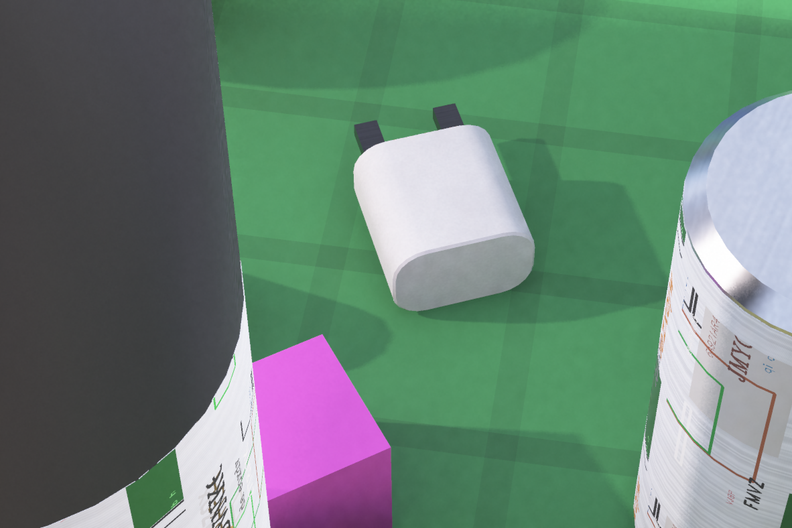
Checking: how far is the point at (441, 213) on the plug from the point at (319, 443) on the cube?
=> 0.082 m
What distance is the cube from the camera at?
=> 0.454 m
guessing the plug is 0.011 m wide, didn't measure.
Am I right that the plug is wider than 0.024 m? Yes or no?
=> yes
